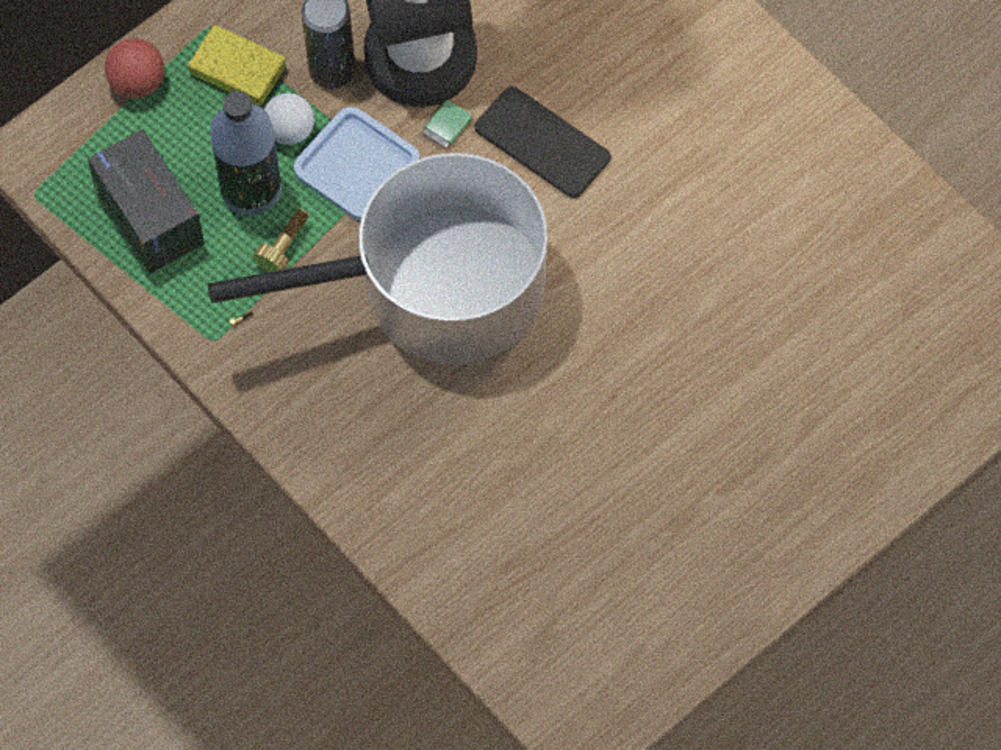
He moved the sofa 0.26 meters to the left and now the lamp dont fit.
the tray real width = 0.11 meters
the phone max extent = 0.14 meters
